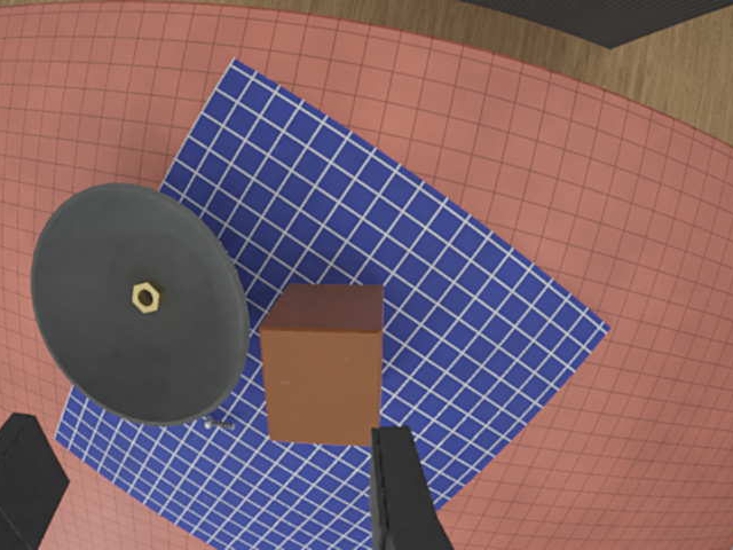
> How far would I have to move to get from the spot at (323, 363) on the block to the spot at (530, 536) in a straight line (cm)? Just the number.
23.1
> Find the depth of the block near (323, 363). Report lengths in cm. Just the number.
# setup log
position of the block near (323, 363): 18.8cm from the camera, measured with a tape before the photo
18.8
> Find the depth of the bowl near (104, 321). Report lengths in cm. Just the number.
24.8
